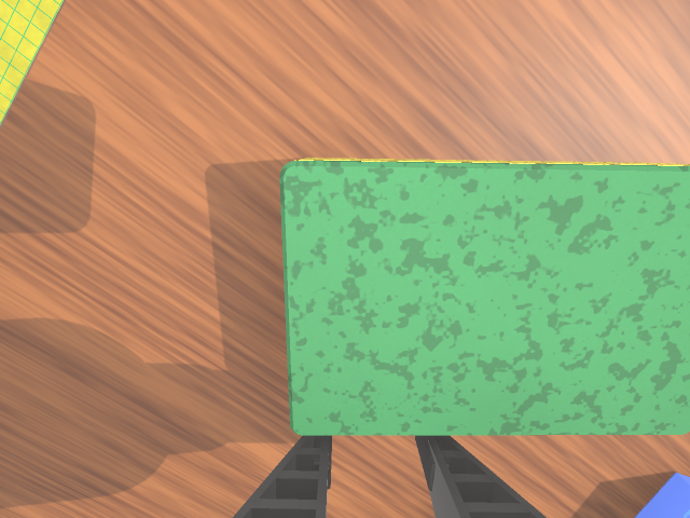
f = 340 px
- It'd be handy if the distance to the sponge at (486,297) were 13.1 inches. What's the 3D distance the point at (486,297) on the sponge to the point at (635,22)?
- 3.4 inches
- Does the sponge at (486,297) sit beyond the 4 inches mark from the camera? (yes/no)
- no
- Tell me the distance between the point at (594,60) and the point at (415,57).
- 2 inches
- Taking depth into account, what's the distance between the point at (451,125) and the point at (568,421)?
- 3.4 inches
